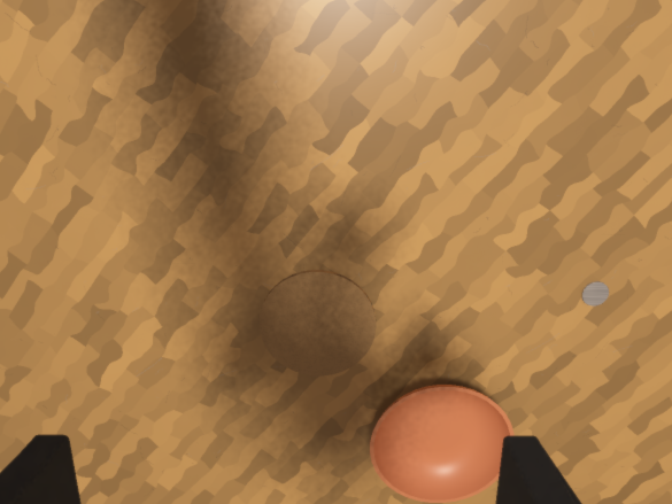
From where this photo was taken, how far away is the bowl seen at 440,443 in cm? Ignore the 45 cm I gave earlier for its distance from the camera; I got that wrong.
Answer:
Its depth is about 41.1cm.
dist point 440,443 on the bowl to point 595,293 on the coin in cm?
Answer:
It comes to 17cm.
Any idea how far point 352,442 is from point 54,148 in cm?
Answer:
roughly 31.1cm
